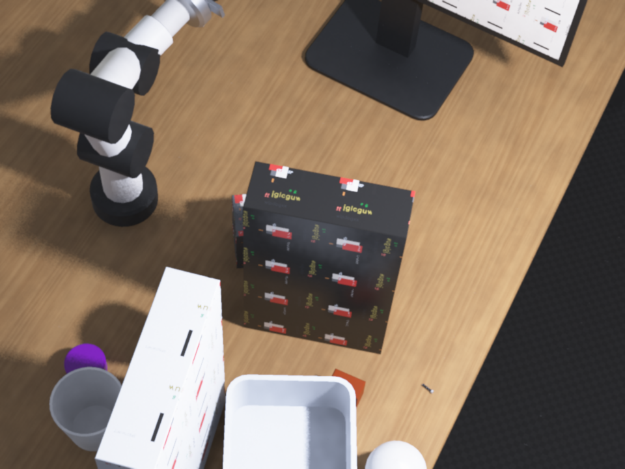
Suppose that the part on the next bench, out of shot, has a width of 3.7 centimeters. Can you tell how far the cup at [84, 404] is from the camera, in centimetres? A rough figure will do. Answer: 145 centimeters
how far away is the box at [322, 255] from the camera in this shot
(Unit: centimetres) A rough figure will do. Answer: 133 centimeters
